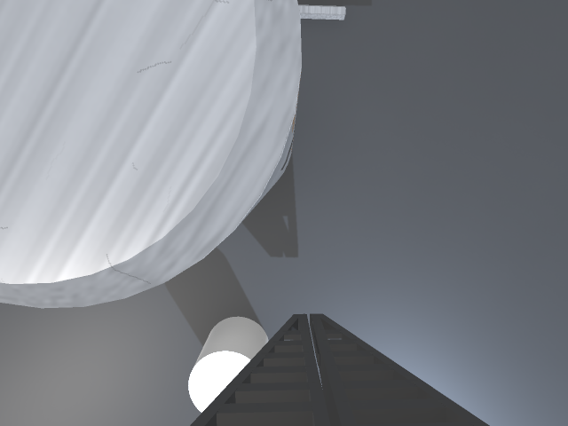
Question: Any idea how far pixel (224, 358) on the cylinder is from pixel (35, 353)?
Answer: ~10.6 centimeters

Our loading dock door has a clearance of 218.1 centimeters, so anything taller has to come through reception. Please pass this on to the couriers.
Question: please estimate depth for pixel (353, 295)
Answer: ~17.3 centimeters

